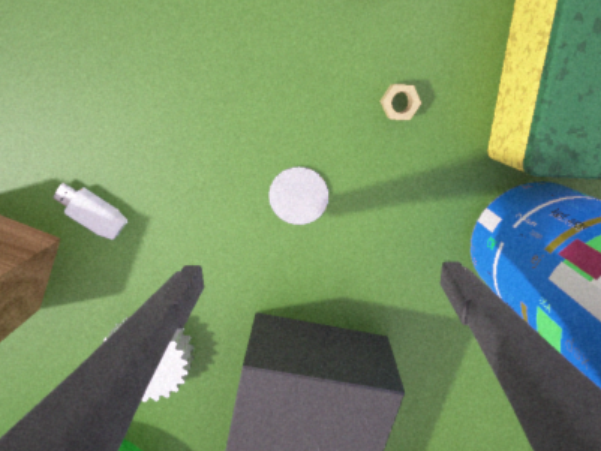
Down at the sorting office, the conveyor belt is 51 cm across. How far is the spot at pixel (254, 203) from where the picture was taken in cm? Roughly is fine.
17 cm
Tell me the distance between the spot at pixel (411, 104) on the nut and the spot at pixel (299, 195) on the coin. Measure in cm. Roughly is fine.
6 cm
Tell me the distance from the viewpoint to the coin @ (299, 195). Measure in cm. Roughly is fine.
16 cm
